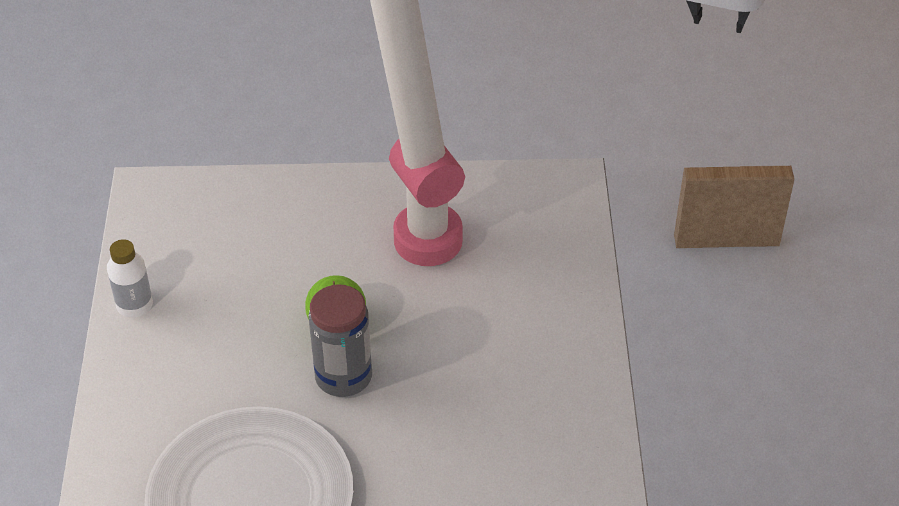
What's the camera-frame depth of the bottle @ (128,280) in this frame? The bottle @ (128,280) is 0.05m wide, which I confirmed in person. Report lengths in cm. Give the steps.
Physical size ≈ 5.0 cm (your figure)
Edge pixels: (110, 282), (146, 274)
Size in pixels = √((146 − 110)² + (282 − 274)²) = 37 px
Focal length ≈ 1590 px
Depth = focal length × physical size / size in pixels = 1590 × 5.0 / 37 = 214.9 cm
